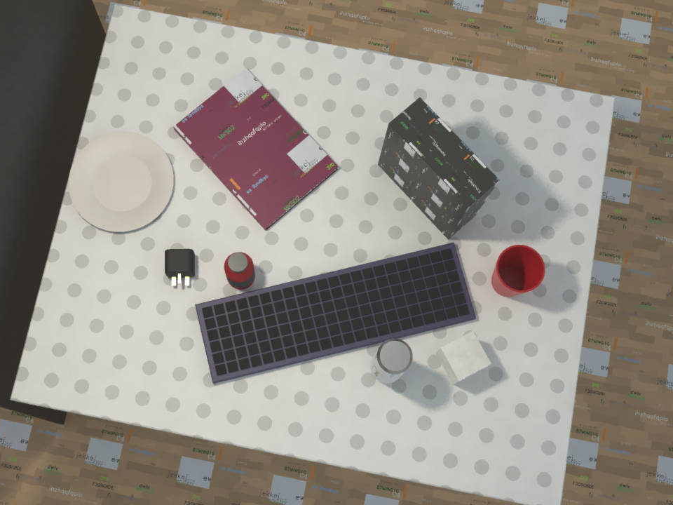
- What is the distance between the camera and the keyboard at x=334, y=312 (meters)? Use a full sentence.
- The range from the camera to the keyboard at x=334, y=312 is 1.61 m.
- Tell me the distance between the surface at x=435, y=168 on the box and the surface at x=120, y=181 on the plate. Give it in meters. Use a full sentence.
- In the real scene, the surface at x=435, y=168 on the box and the surface at x=120, y=181 on the plate are separated by 0.53 m, point to point.
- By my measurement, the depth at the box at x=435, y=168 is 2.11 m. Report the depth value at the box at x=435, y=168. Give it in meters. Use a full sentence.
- The box at x=435, y=168 is at a depth of 2.11 m.
